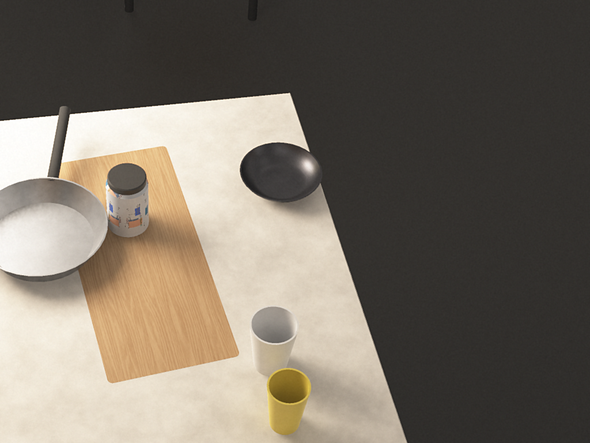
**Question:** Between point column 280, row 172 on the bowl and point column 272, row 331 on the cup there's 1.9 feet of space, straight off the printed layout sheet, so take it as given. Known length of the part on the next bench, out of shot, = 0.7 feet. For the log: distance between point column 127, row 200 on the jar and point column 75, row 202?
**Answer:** Around 0.7 feet.

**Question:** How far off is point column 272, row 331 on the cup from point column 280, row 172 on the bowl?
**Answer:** 1.9 feet.

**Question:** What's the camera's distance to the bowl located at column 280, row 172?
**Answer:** Around 10.9 feet.

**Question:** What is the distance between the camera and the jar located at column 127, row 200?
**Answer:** Around 9.9 feet.

